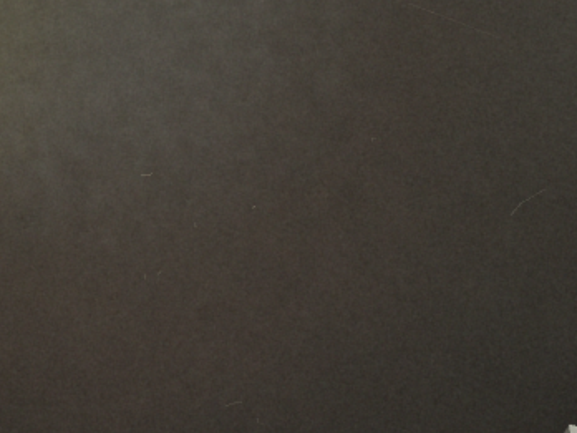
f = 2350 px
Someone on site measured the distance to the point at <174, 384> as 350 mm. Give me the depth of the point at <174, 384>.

350 mm.

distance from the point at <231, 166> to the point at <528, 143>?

Roughly 41 mm.

